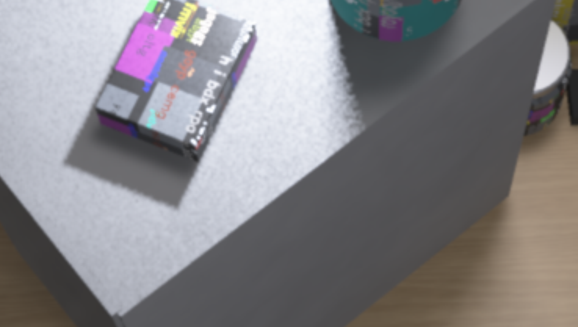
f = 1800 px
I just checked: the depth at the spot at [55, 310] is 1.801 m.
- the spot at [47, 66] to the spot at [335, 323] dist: 0.512 m.
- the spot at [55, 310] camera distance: 1.801 m.
